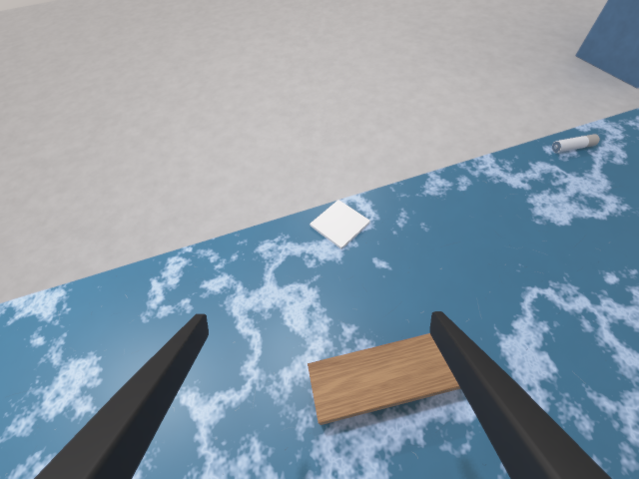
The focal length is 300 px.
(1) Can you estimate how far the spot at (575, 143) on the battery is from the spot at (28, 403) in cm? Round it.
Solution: Approx. 63 cm.
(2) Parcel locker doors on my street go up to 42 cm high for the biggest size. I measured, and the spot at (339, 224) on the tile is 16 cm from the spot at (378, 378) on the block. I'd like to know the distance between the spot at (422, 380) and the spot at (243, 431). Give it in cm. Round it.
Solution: Approx. 14 cm.
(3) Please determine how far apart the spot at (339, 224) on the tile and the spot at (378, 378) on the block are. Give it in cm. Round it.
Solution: 16 cm.
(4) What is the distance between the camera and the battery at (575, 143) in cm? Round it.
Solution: Approx. 36 cm.
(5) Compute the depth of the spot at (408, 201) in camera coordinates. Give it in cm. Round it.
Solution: Approx. 34 cm.
